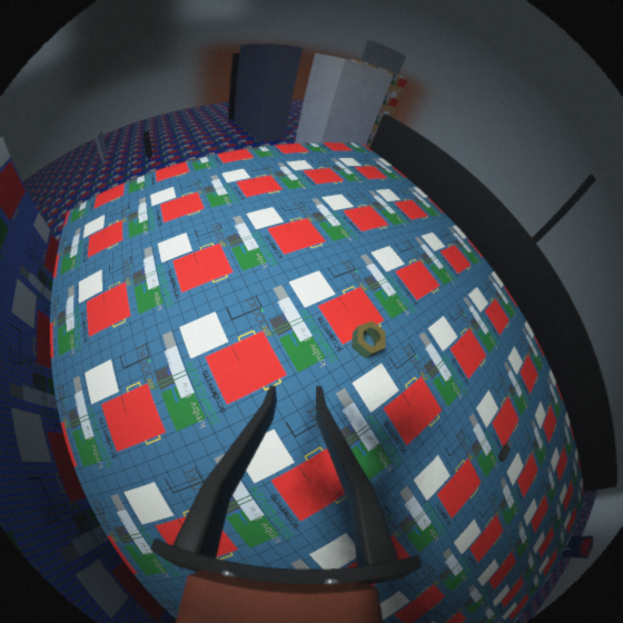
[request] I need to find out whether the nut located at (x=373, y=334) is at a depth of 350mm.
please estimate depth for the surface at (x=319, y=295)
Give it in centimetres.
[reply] 32 cm
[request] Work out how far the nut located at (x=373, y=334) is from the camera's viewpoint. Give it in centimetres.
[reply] 30 cm
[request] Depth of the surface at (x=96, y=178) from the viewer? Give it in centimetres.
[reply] 138.3 cm
